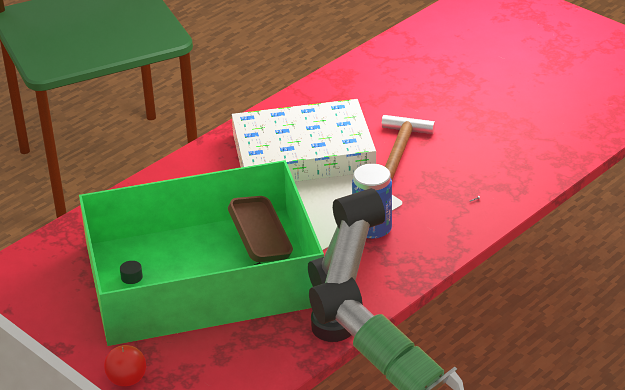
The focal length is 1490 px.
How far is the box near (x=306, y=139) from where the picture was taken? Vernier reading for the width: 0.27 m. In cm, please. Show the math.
Physical size = 27.0 cm (from the question)
Opposite edges: (237, 150), (369, 134)
Size in the image = √((369 - 237)² + (150 - 134)²) = 133 px
Distance = focal length · physical size / size in the image = 1490 · 27.0 / 133 = 302.5 cm
